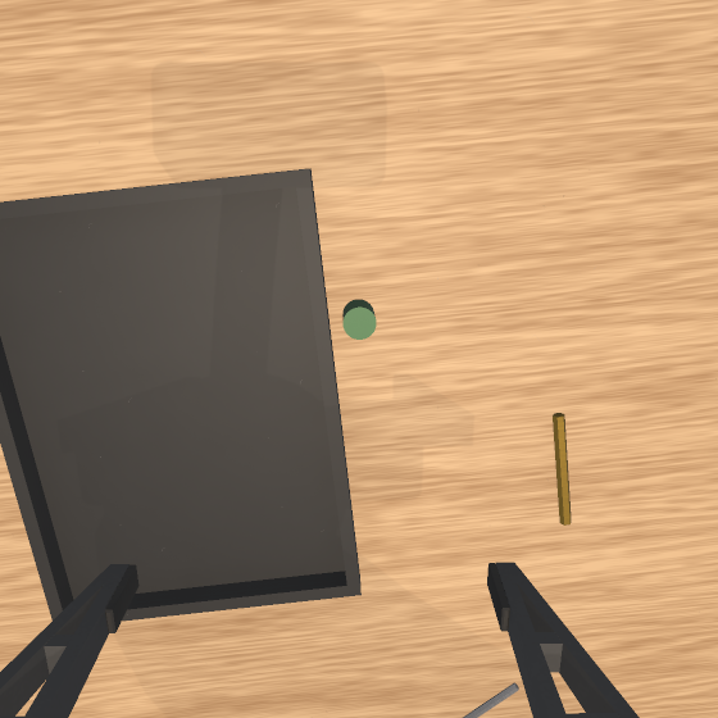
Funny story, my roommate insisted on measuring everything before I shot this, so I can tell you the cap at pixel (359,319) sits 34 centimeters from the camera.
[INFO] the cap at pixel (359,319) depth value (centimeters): 34
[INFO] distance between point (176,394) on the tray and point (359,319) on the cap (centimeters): 11
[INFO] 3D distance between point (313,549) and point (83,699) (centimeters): 19
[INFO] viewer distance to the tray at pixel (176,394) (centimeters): 37
